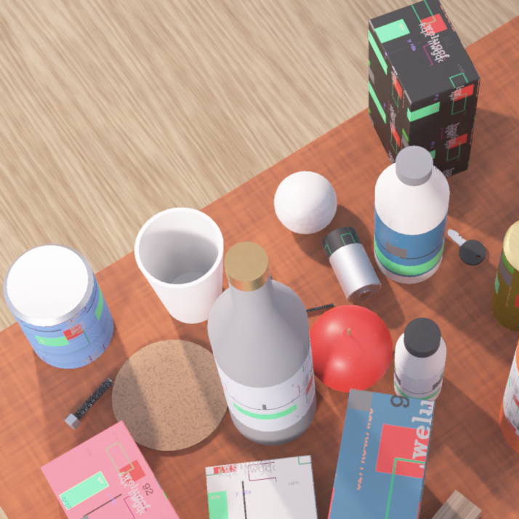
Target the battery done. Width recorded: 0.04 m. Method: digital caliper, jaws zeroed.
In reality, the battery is 0.04 m wide.
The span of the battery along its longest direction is 0.08 m.
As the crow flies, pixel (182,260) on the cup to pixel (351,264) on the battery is 0.19 m.
